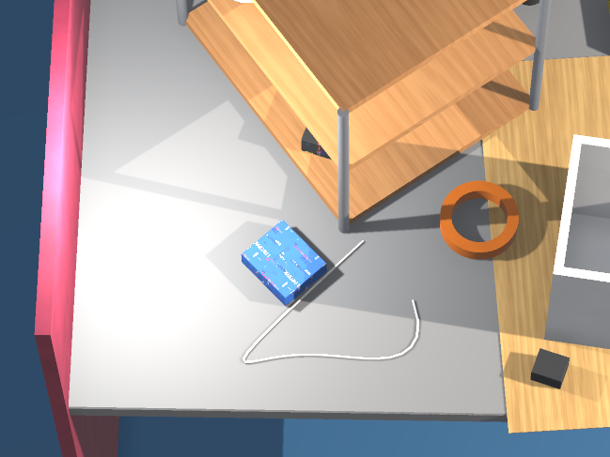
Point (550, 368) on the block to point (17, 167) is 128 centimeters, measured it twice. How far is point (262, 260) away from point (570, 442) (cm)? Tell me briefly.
91 centimeters
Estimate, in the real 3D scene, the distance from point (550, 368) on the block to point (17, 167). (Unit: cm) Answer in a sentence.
It's 128 centimeters, as stated.
